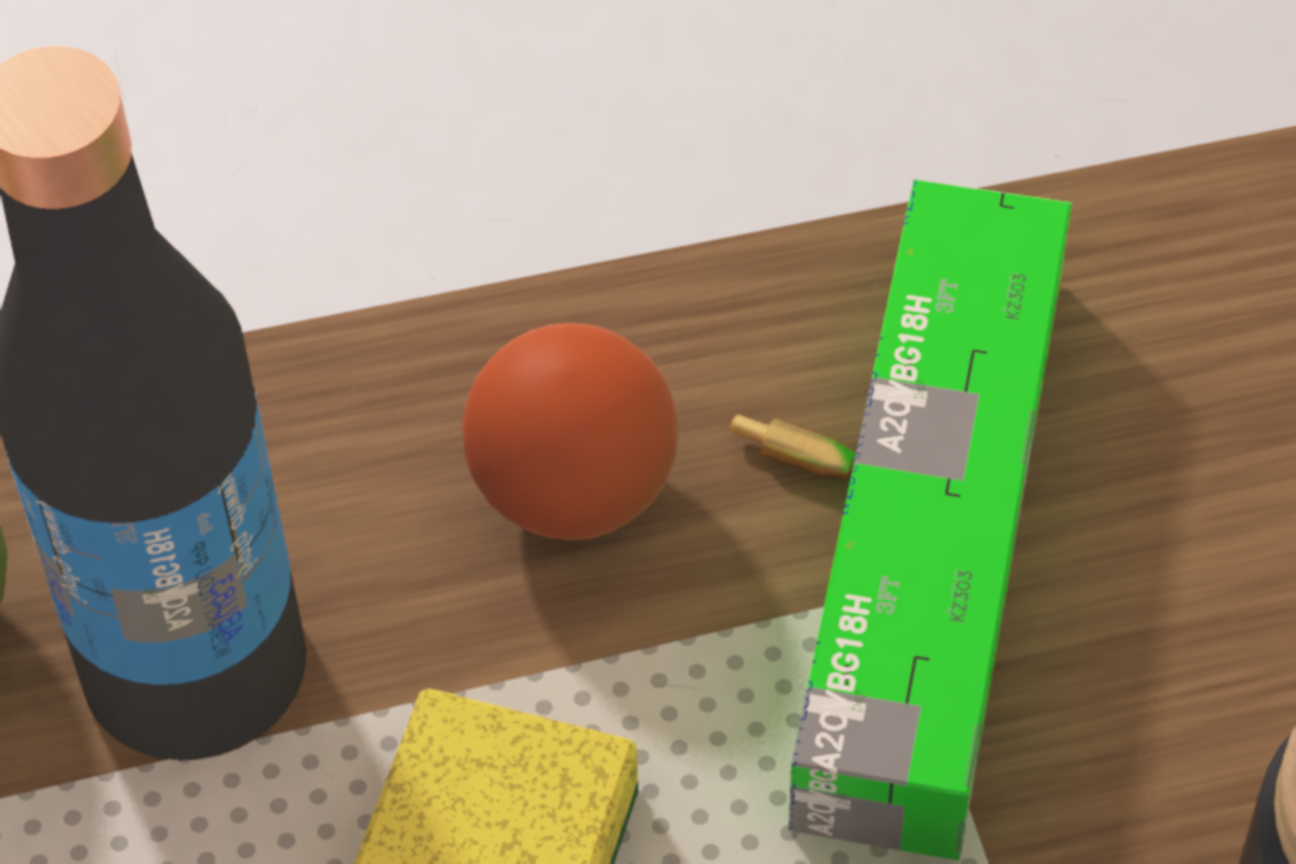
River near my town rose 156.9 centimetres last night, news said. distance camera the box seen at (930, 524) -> 85.3 centimetres.
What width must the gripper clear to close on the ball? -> 5.6 centimetres.
